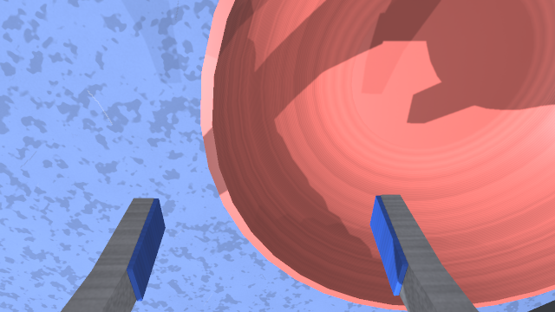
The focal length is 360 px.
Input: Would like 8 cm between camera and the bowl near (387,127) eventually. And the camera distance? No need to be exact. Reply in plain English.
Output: Relative to the camera, the bowl near (387,127) sits at a depth of 15 cm.
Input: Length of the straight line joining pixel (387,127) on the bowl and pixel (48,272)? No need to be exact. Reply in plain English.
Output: A straight line from pixel (387,127) on the bowl to pixel (48,272) would be 19 cm long.
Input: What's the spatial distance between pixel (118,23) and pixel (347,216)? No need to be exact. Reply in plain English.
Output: Measured in 3D, the distance from pixel (118,23) to pixel (347,216) is 11 cm.
